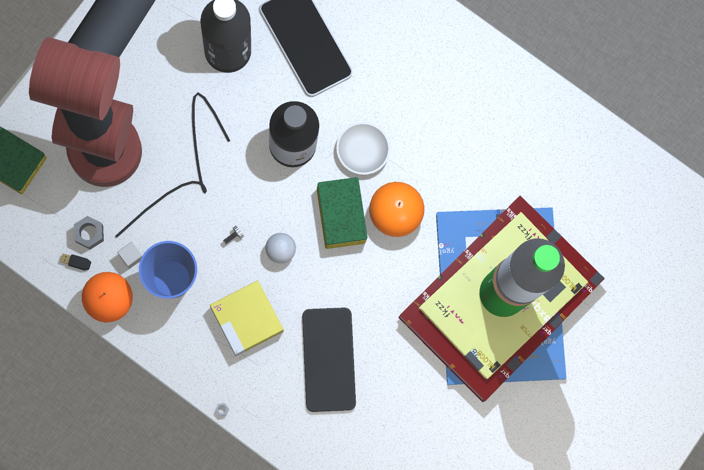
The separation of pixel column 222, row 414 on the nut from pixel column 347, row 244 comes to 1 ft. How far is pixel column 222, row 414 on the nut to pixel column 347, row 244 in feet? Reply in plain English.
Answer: A string stretched from pixel column 222, row 414 on the nut to pixel column 347, row 244 would measure 1 ft.
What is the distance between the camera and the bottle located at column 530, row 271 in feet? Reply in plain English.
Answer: Relative to the camera, the bottle located at column 530, row 271 sits at a depth of 5.6 ft.
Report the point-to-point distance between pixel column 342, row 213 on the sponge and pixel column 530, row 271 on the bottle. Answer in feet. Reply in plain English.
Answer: The segment joining pixel column 342, row 213 on the sponge and pixel column 530, row 271 on the bottle has a length of 1.2 ft.
